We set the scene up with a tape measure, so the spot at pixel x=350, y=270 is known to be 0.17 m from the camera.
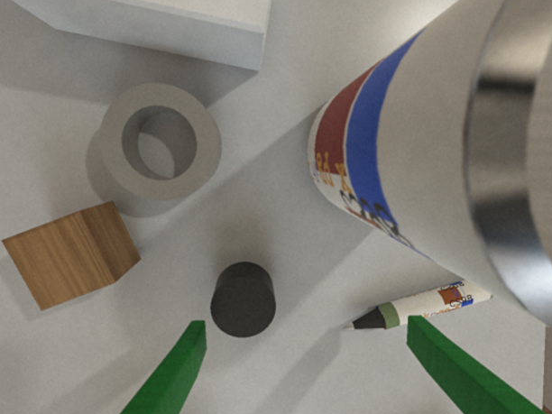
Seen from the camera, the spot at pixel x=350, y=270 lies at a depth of 0.17 m.
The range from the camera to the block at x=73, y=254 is 0.12 m.
